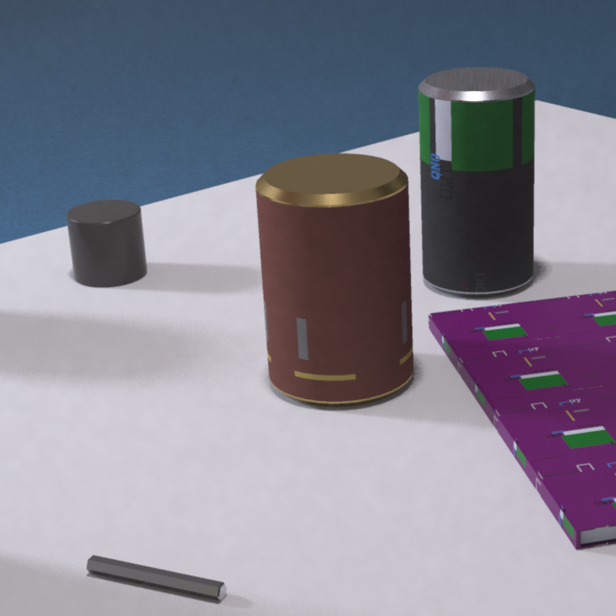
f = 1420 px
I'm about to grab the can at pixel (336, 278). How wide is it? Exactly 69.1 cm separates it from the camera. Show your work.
Depth = 69.1 cm (as stated)
Edge pixels: (263, 283), (410, 277)
Apparent size = √((410 - 263)² + (283 - 277)²) = 147 px
Physical size = depth · apparent size / focal length = 69.1 · 147 / 1420 = 7.2 cm
